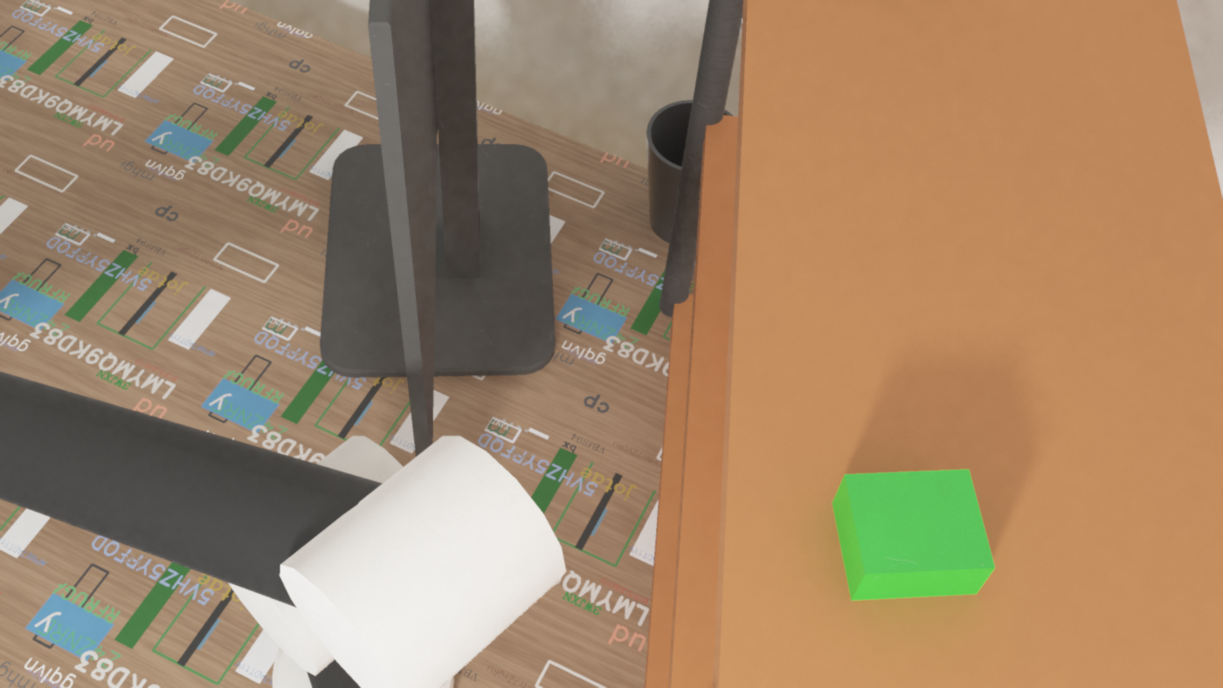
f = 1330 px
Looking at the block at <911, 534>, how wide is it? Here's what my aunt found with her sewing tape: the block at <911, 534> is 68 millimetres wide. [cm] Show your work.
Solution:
True size ≈ 6.8 cm (your figure)
Answer: 6.8 cm
